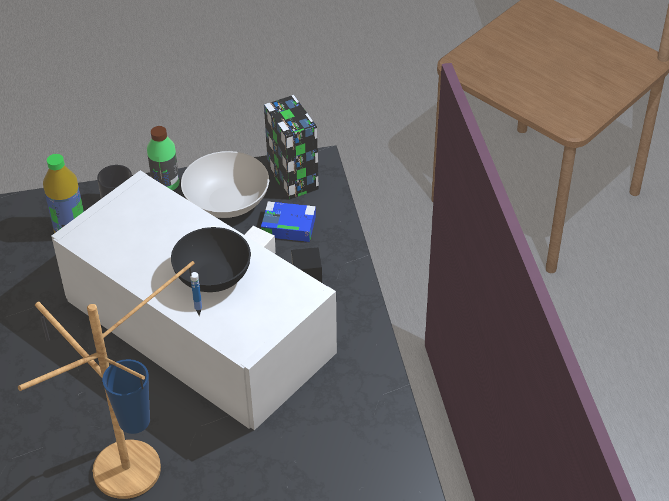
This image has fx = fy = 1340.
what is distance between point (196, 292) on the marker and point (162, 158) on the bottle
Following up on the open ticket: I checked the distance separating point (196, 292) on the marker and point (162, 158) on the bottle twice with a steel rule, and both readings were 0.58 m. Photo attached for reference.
0.58 m
